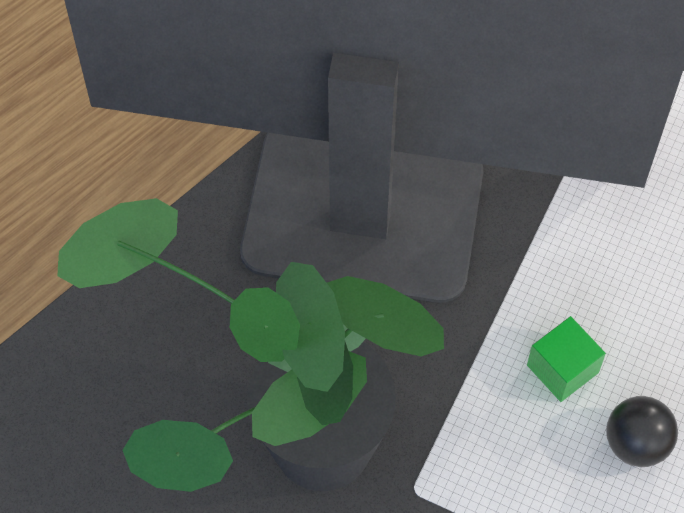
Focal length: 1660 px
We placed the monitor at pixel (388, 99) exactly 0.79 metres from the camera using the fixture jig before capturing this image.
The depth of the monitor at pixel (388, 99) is 0.79 metres.
